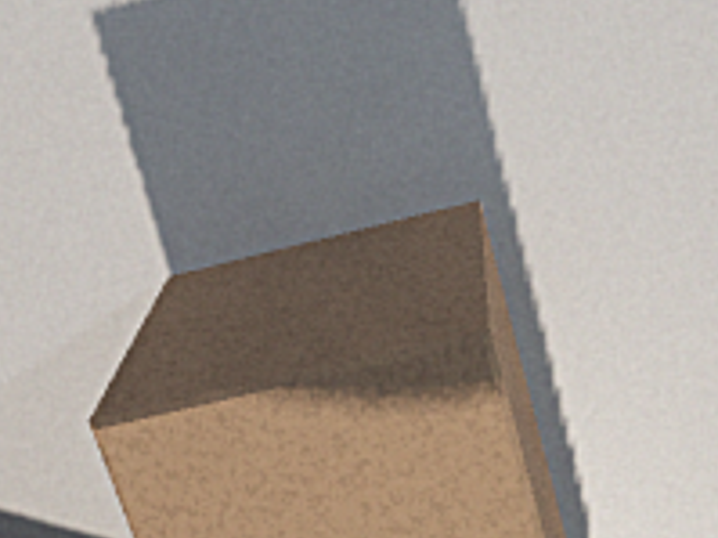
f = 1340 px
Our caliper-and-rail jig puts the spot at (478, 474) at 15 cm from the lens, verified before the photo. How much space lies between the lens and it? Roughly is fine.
15 cm.
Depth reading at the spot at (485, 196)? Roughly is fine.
19 cm.
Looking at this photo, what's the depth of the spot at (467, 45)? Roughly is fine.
18 cm.
